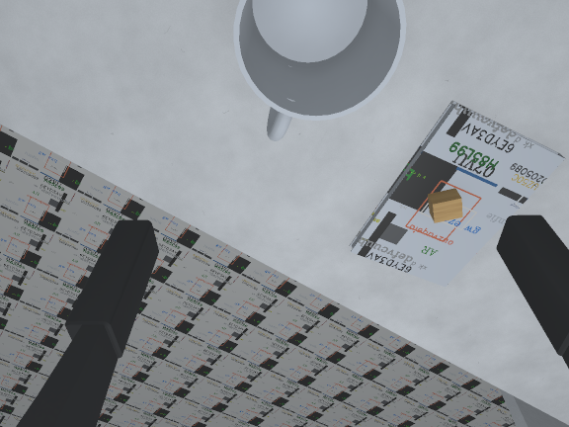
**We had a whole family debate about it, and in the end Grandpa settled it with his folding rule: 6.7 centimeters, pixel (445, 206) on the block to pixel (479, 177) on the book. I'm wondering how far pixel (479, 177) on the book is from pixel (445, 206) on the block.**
6.7 centimeters

